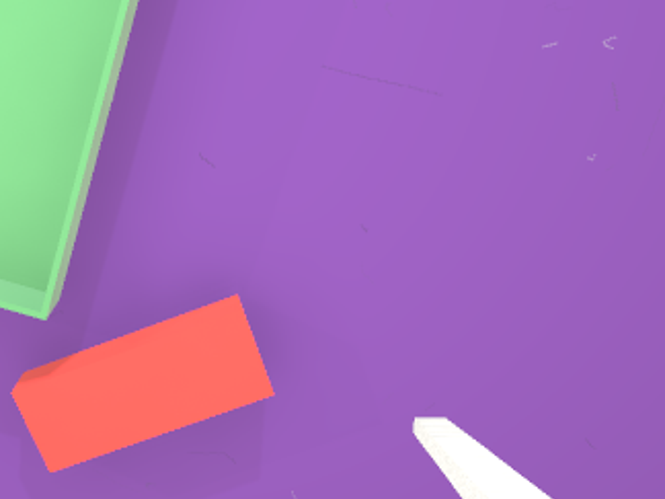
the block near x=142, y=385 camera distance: 22.2 cm
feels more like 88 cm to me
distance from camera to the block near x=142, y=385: 22.2 cm
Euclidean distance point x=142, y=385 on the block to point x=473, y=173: 14.2 cm
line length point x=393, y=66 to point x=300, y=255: 7.2 cm
